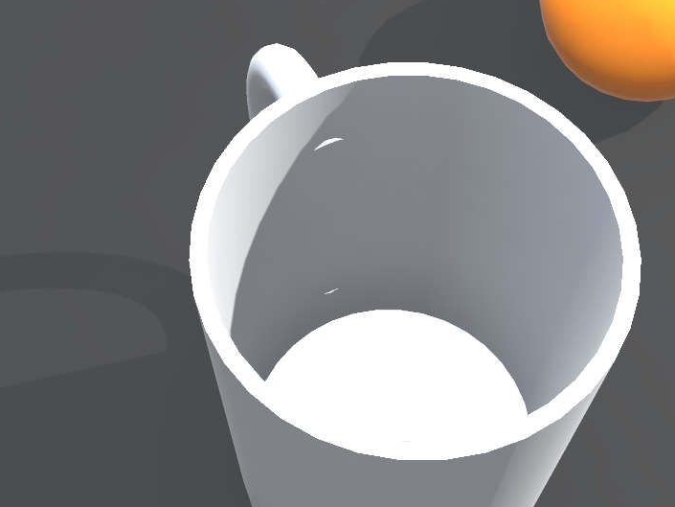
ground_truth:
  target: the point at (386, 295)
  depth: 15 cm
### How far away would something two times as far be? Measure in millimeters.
300 mm.

